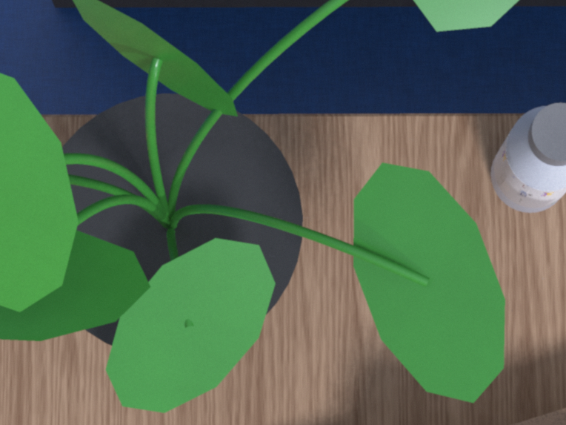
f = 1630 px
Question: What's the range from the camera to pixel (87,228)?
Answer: Roughly 798 millimetres from the viewpoint.

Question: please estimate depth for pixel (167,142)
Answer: Somewhere near 806 millimetres.

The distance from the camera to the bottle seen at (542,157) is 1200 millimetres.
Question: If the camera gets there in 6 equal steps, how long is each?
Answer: That would be 200 millimetres.

